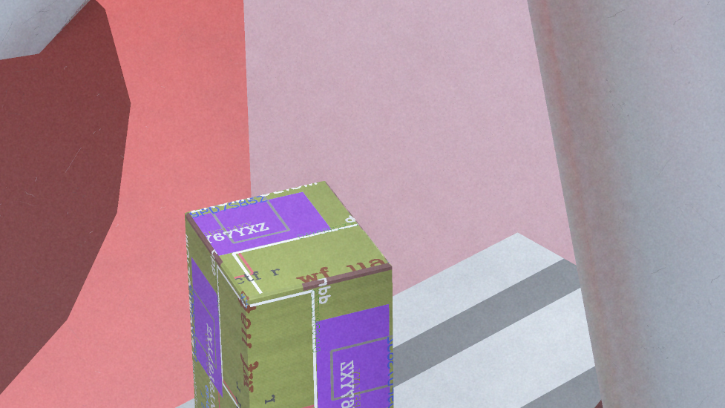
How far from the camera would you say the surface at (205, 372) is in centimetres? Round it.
About 82 cm

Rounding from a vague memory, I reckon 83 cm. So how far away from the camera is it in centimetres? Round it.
About 82 cm

